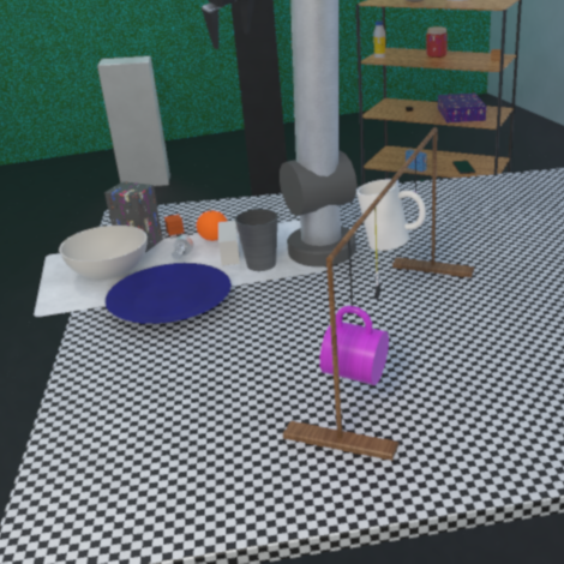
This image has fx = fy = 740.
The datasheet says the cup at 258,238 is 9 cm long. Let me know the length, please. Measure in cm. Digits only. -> 9
